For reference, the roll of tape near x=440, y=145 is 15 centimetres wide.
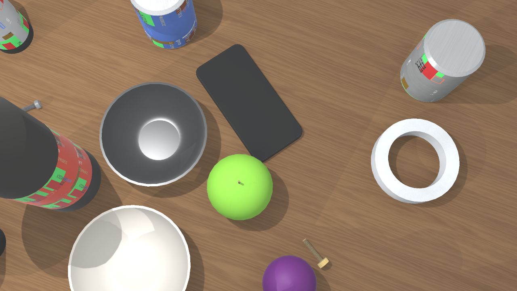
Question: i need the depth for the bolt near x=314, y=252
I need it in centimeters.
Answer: 87 centimetres.

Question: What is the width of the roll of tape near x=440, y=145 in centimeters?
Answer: 15 centimetres.

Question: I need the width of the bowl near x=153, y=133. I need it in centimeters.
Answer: 18 centimetres.

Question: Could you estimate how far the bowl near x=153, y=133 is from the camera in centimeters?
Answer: 91.7 centimetres.

